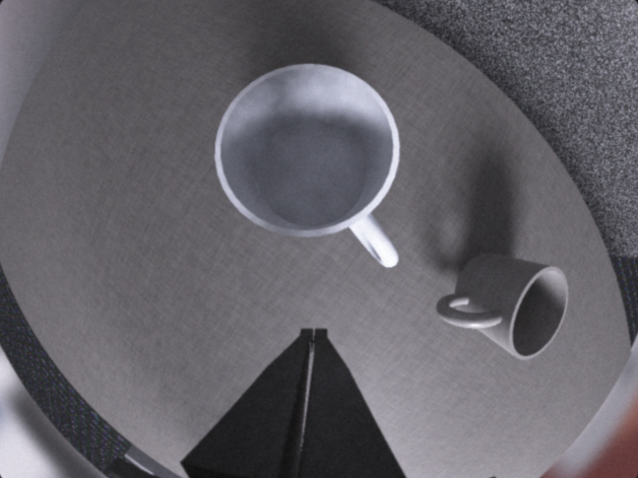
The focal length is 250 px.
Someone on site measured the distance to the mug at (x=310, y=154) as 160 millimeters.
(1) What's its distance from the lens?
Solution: Using the given value, 160 millimeters.
